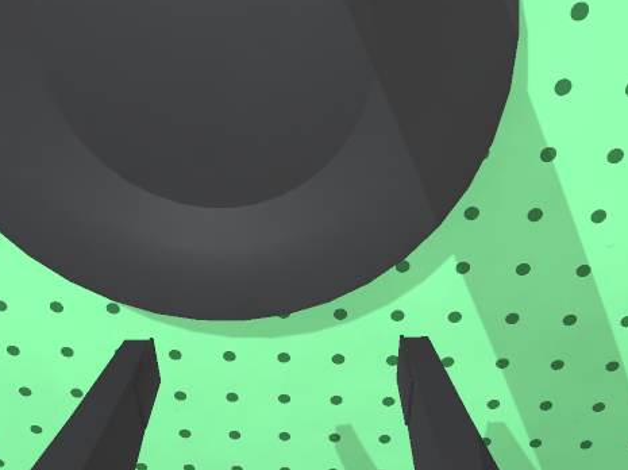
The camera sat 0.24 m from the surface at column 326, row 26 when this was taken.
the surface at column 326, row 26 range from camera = 0.24 m
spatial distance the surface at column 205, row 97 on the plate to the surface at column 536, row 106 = 0.142 m
